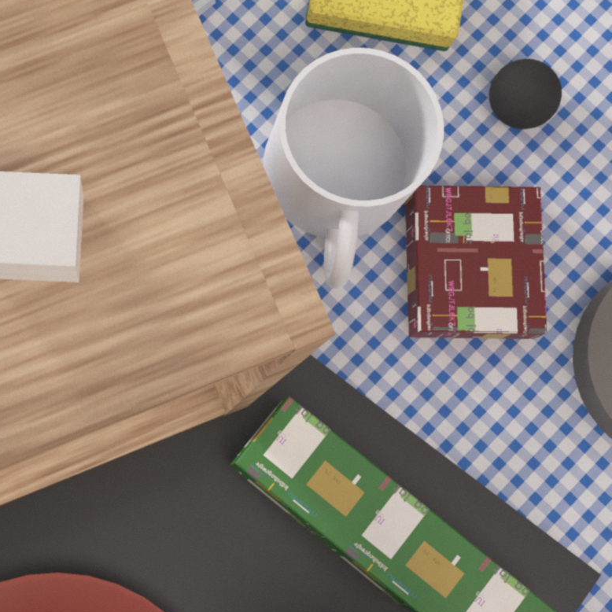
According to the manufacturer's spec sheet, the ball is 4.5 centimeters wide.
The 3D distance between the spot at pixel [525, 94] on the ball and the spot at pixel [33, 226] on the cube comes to 48.1 centimeters.
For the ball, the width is 4.5 centimeters.
